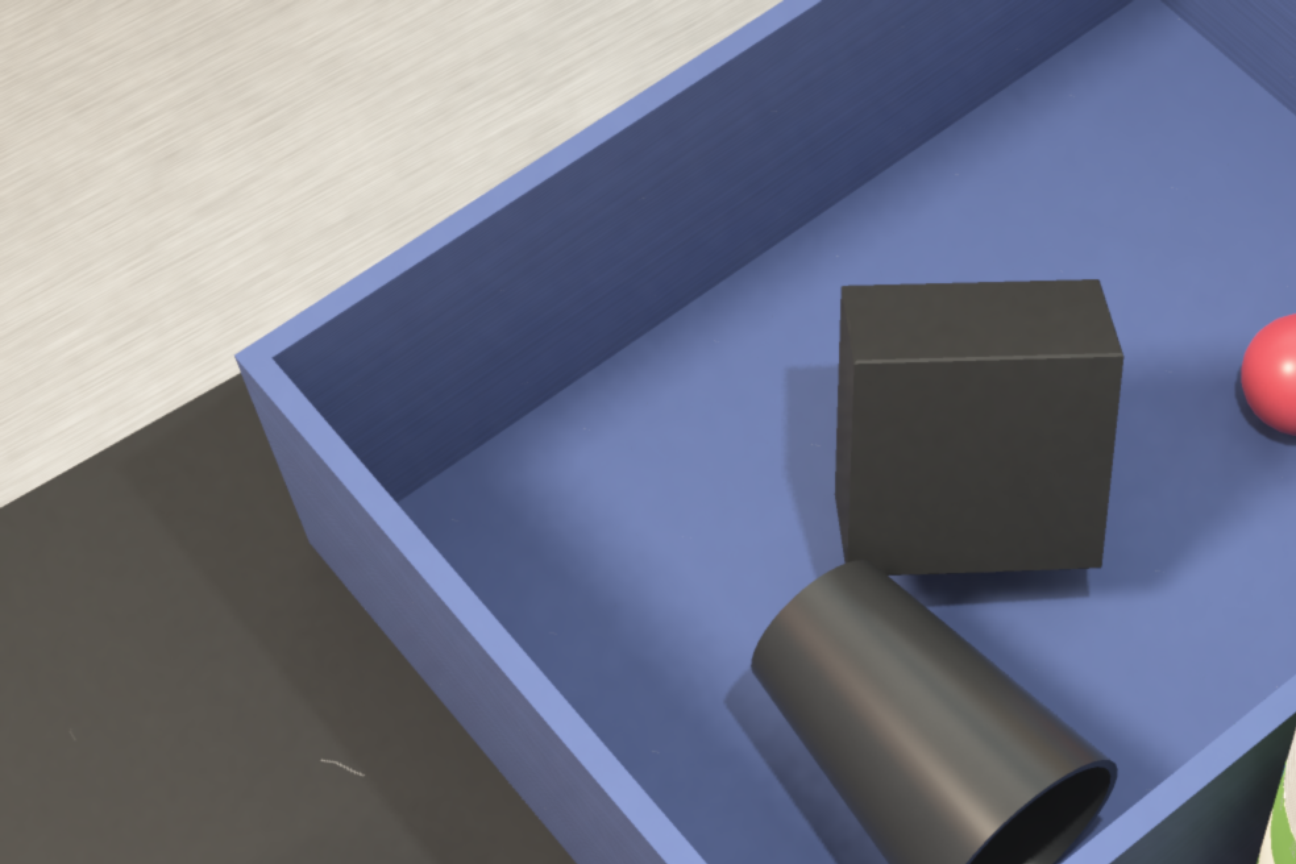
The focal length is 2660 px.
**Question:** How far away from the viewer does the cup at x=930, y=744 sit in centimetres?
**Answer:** Approximately 80.5 cm.

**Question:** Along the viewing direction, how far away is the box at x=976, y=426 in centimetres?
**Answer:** I'd estimate 84.1 cm.

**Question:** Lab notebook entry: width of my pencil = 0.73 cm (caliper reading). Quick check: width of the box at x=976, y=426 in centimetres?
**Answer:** It measures about 8.9 cm.

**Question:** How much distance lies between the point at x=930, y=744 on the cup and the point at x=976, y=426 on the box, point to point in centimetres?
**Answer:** Around 10.5 cm.

